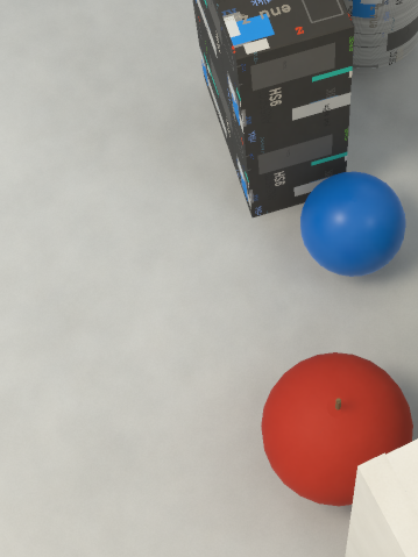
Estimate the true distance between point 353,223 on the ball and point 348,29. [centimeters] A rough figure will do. ~11 centimetres
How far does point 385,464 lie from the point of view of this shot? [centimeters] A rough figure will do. ~38 centimetres
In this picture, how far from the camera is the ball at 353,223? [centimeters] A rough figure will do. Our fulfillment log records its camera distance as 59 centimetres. 59 centimetres
